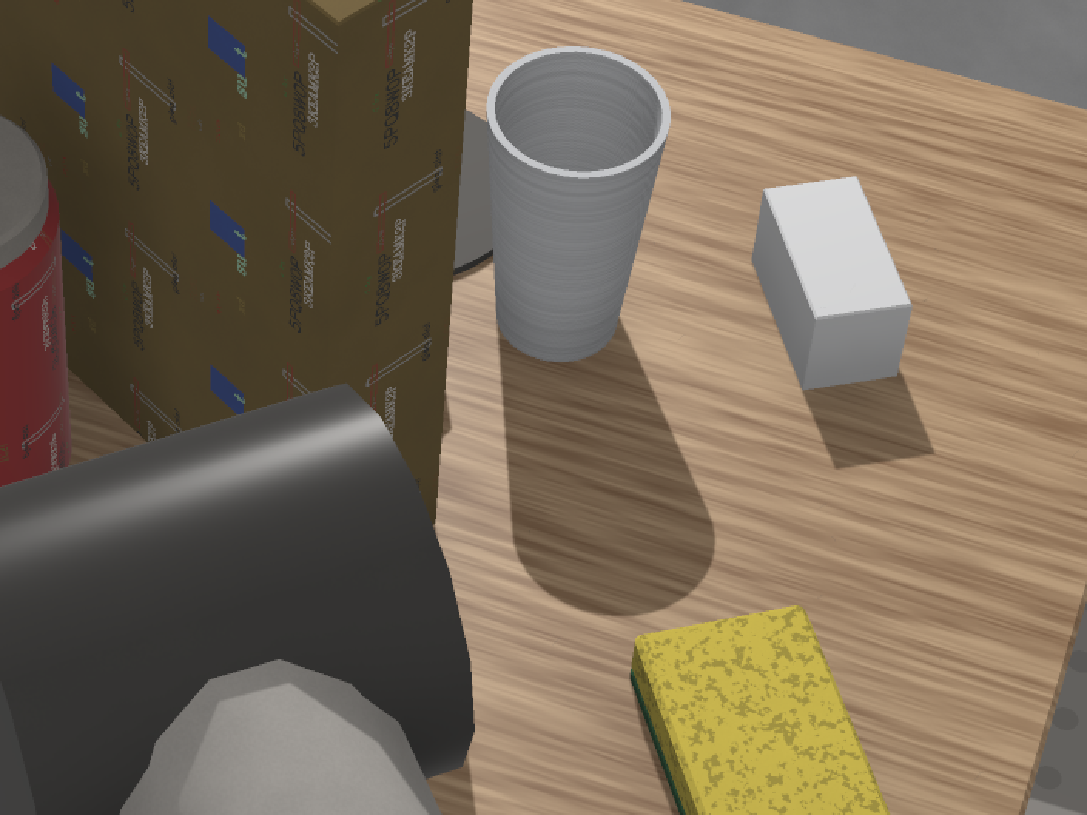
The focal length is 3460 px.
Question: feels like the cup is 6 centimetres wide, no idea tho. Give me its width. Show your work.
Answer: Depth ≈ 126.8 cm
Opposite edges: (491, 207), (649, 200)
Span in the image = √((649 - 491)² + (207 - 200)²) = 158 px
Actual span = depth × span in the image / focal length = 126.8 × 158 / 3460 = 5.8 cm
